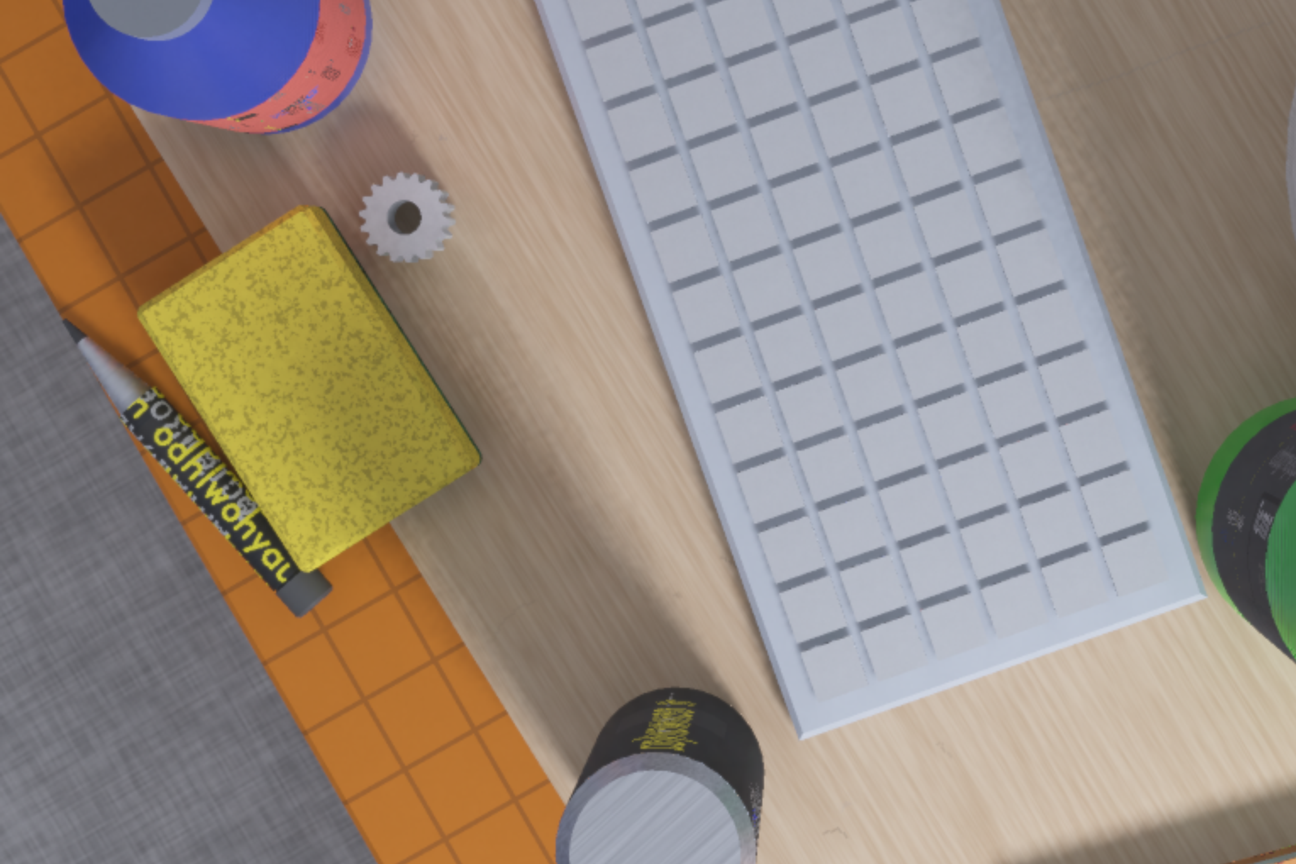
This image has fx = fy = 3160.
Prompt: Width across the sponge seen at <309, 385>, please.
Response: approx. 2.5 inches

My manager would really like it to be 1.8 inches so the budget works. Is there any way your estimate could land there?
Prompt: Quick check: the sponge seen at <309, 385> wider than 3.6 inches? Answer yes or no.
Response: no

